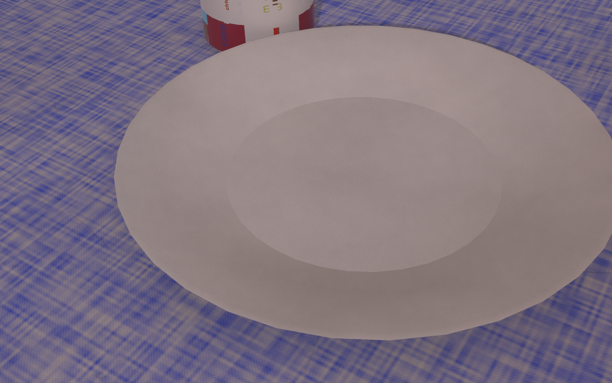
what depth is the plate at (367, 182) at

335 mm

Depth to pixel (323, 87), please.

392 mm

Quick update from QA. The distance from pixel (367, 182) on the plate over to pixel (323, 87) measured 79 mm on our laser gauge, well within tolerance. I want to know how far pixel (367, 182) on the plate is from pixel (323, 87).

79 mm

